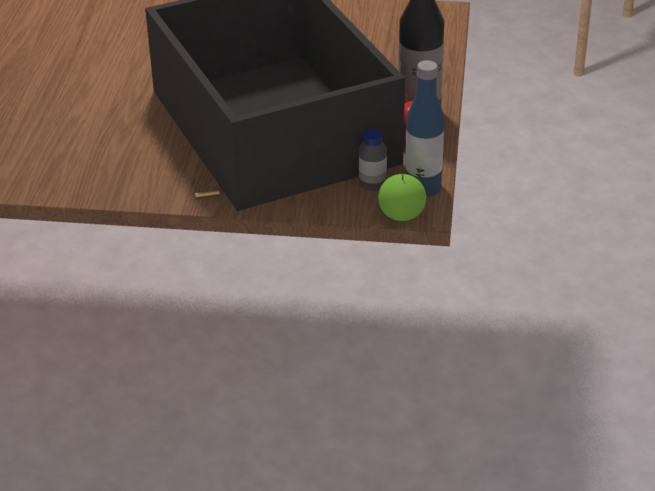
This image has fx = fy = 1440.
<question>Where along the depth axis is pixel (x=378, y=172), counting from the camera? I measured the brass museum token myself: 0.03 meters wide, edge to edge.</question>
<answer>Its depth is about 2.34 meters.</answer>
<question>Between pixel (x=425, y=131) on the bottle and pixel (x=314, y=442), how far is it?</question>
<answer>Close to 0.89 meters.</answer>
